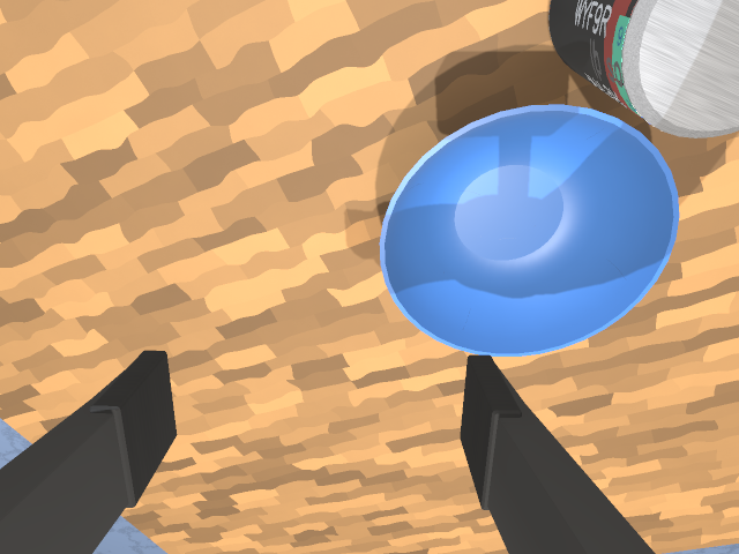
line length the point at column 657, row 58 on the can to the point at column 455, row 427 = 36 centimeters
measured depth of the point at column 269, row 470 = 50 centimeters
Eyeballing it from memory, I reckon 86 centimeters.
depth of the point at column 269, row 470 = 50 centimeters
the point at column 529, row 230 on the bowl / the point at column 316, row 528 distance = 44 centimeters
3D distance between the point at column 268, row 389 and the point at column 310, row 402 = 4 centimeters
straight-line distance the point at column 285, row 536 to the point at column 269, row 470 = 13 centimeters
